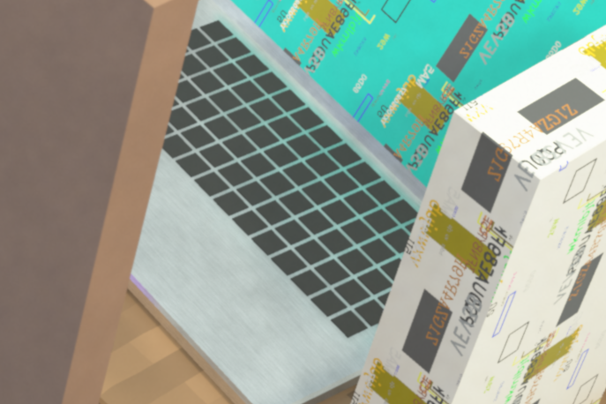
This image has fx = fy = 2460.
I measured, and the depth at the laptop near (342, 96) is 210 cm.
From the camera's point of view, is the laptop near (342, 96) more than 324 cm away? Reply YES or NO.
NO.
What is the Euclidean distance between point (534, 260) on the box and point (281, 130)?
About 50.1 cm.
